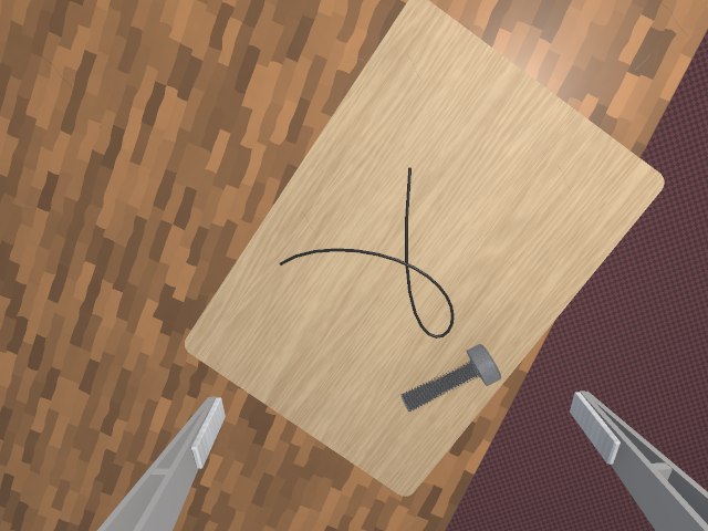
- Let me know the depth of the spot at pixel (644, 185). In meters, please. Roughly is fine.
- 0.34 meters
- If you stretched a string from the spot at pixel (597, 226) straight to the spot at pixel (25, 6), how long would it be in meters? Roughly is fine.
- 0.6 meters
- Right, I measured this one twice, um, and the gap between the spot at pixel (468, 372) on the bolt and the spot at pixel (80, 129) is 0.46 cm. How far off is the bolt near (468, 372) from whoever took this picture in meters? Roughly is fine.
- 0.35 meters
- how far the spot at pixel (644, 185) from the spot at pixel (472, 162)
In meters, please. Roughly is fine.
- 0.17 meters
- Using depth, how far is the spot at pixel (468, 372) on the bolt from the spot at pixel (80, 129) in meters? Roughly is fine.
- 0.46 cm can't be right. It looks like about 0.46 meters.
